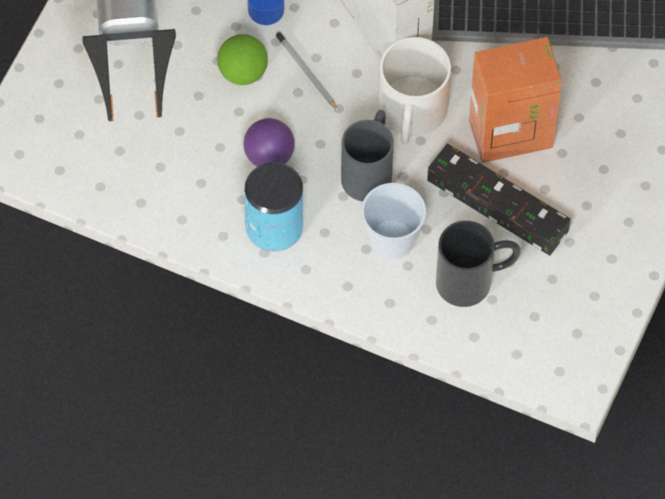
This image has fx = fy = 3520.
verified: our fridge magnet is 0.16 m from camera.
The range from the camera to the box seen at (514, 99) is 4.43 m.
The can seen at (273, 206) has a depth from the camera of 4.4 m.
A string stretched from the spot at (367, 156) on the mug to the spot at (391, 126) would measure 0.05 m.
